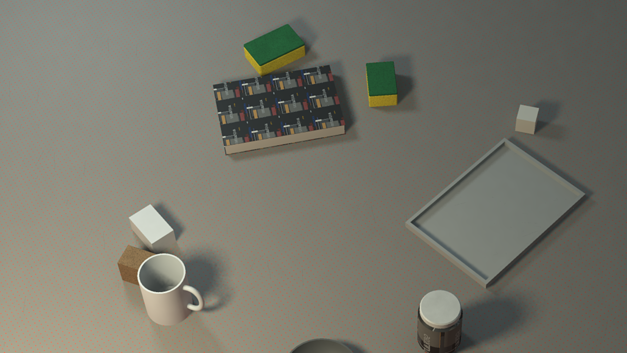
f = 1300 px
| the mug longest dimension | 0.4 feet |
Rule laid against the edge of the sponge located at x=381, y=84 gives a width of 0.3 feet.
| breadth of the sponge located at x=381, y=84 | 0.3 feet |
